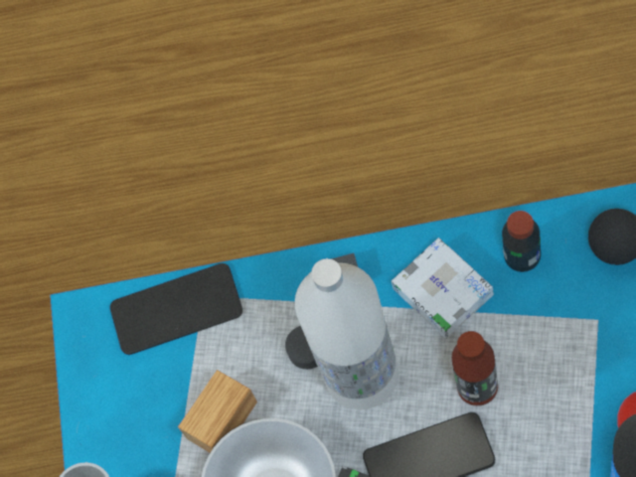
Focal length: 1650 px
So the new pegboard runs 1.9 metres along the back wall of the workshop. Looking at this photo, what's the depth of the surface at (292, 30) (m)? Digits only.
3.07
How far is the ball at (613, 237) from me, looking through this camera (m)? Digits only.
1.9
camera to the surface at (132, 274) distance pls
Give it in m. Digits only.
2.91
